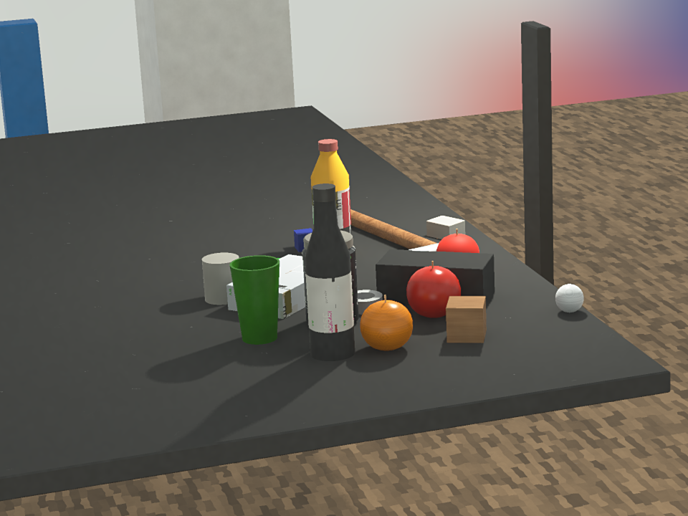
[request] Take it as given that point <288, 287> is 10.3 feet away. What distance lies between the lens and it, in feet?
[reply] 10.3
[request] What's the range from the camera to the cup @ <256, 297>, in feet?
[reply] 9.7
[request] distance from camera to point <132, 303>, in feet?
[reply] 10.7
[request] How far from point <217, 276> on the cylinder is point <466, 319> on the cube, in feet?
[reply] 1.7
